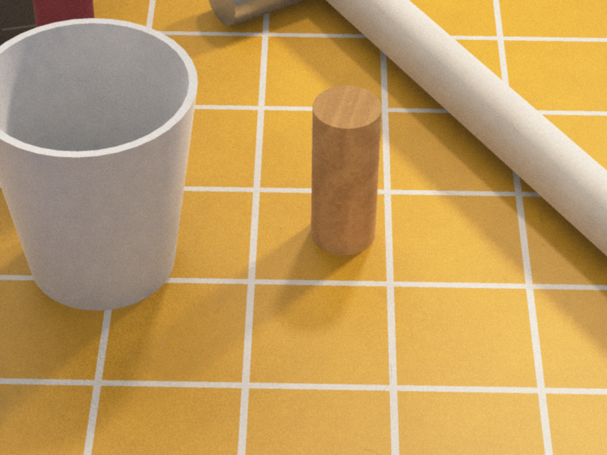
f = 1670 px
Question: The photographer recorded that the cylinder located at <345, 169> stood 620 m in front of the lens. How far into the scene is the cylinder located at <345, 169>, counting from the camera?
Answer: That 620 m doesn't fit this picture. I'd estimate 617 mm.

